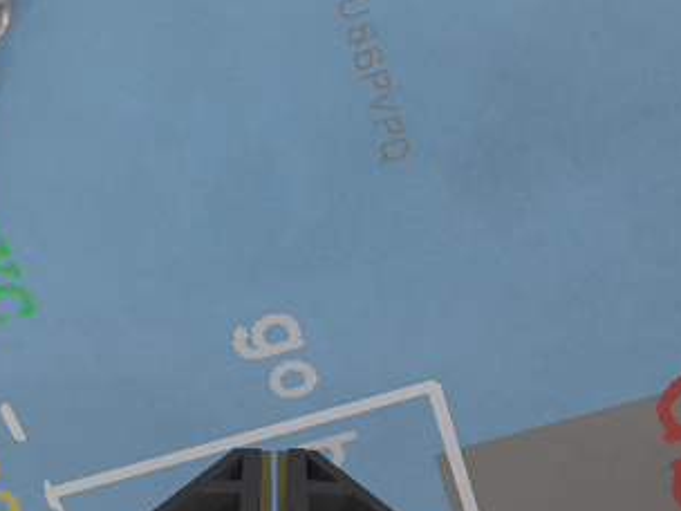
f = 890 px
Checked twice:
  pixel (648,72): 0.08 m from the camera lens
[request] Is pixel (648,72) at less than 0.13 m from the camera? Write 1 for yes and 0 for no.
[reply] 1
